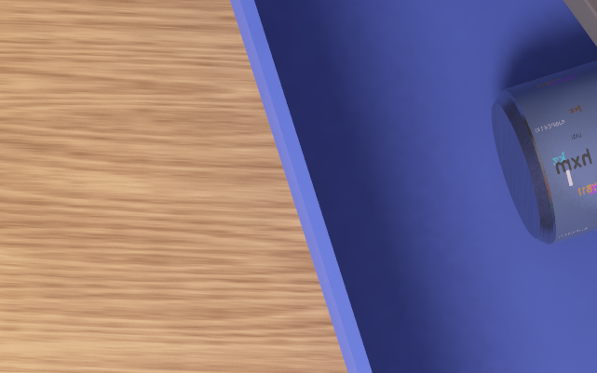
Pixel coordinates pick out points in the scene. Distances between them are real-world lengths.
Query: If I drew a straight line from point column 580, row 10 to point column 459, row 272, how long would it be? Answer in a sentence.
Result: Taking depth into account, point column 580, row 10 and point column 459, row 272 are 6.2 in apart.
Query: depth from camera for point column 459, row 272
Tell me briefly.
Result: The scene depth at point column 459, row 272 is 24.5 in.
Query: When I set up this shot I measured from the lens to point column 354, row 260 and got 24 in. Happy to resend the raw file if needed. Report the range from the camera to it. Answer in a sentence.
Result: Measured from the camera, point column 354, row 260 is 24 in away.
